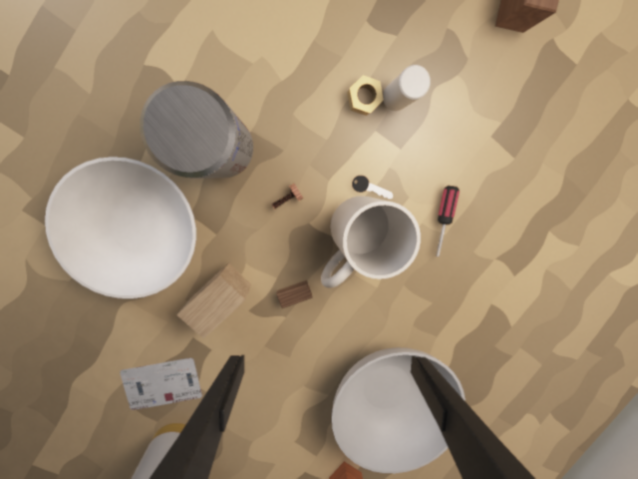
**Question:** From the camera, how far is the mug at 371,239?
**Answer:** 373 millimetres.

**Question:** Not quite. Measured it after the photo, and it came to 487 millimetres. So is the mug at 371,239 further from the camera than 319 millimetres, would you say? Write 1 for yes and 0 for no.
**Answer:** 1

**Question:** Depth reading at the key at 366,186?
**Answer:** 472 millimetres.

